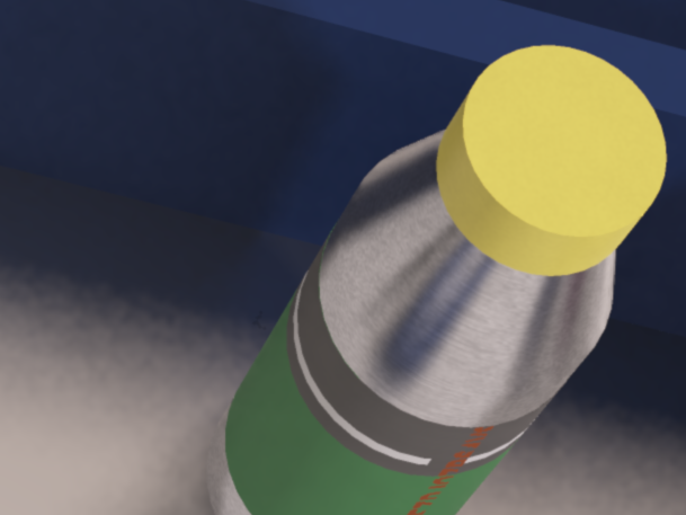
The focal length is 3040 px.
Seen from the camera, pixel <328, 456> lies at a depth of 48 cm.
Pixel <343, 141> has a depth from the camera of 53 cm.
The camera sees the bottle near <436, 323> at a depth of 44 cm.
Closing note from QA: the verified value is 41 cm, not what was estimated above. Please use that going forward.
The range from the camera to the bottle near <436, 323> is 41 cm.
